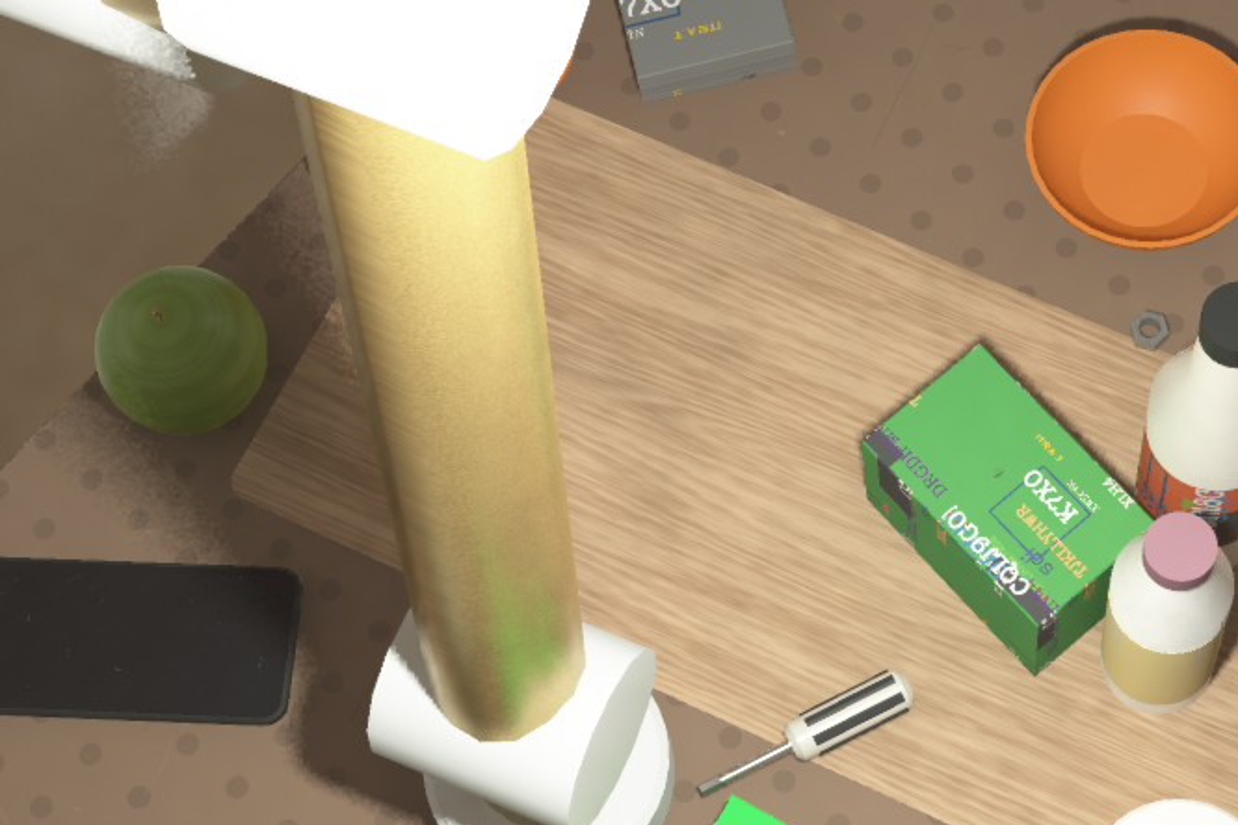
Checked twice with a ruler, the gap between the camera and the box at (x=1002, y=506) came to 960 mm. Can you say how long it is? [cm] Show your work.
Distance ≈ 96.0 cm (as stated)
Endpoints: (910, 403), (1104, 610)
Apparent span = √((1104 - 910)² + (610 - 403)²) = 284 px
Focal length ≈ 2810 px
Real span = distance × apparent span / focal length = 96.0 × 284 / 2810 = 9.7 cm
